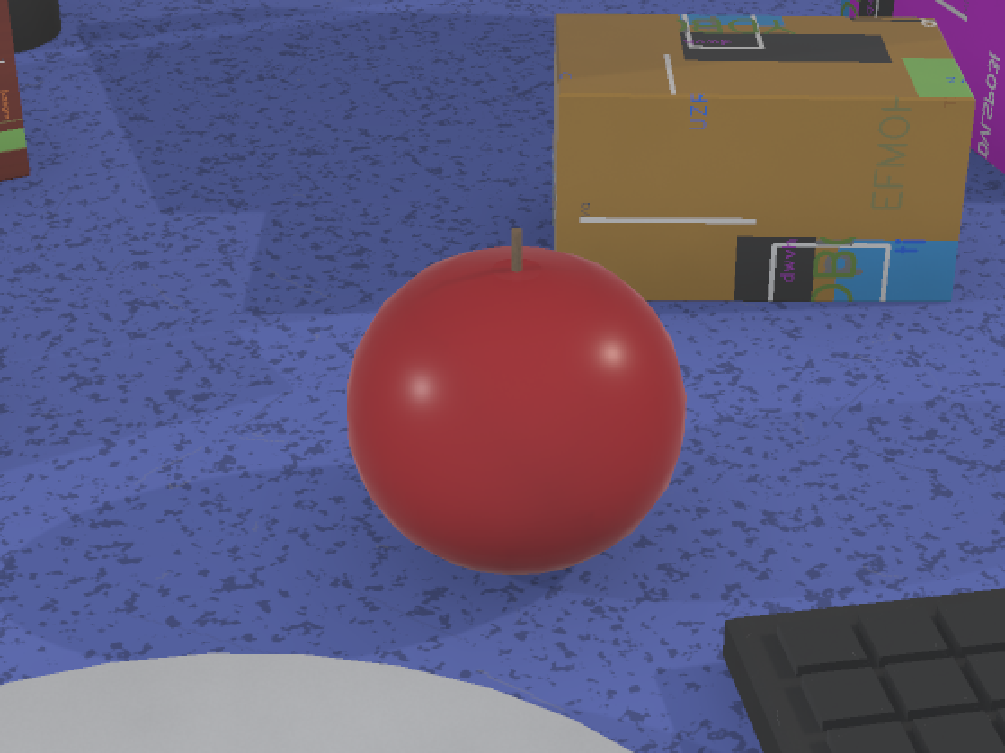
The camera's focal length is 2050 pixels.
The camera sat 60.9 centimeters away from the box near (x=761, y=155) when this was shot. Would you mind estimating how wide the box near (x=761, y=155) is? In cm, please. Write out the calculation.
Depth = 60.9 cm, as given
Opposite edges: (554, 156), (968, 161)
Size in the image = sqrt((968 - 554)^2 + (161 - 156)^2) = 414 px
Physical size = depth * size in the image / focal length = 60.9 * 414 / 2050 = 12.3 cm
